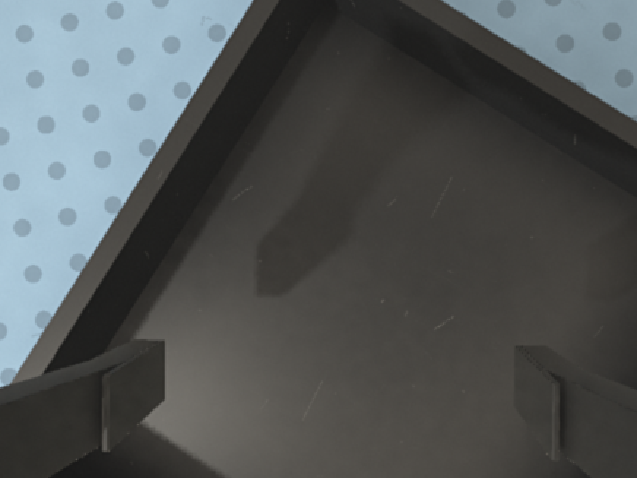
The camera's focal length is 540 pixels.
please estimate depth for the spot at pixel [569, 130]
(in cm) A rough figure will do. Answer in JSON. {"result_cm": 17}
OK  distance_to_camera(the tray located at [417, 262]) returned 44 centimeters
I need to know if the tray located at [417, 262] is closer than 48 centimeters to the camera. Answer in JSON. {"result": true}
